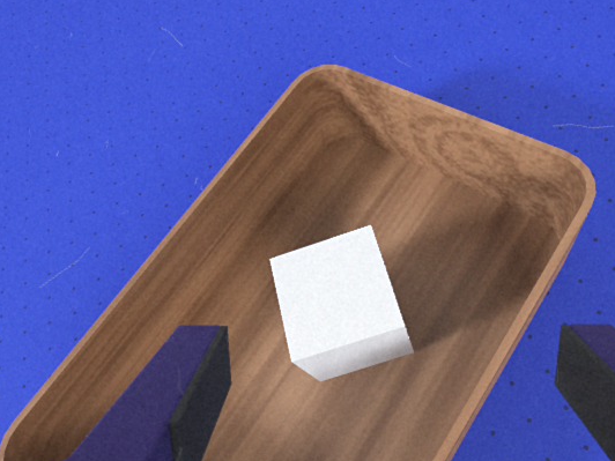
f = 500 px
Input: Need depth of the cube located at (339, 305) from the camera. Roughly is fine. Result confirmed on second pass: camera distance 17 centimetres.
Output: 17 centimetres
